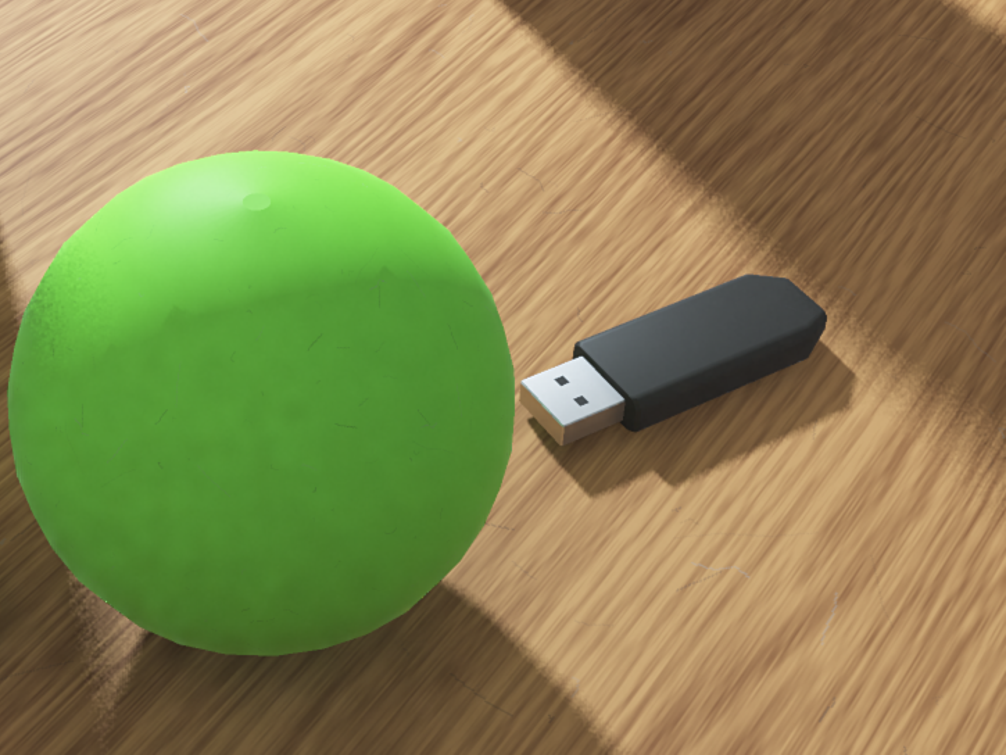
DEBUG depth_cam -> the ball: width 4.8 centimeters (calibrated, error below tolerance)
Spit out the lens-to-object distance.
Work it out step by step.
Physical size = 4.8 cm (your figure)
Edge pixels: (9, 403), (514, 403)
Size in the image = 514 − 9 = 505 px
Focal length ≈ 1930 px
Depth = focal length × physical size ÷ size in the image = 1930 × 4.8 ÷ 505 = 18.3 cm
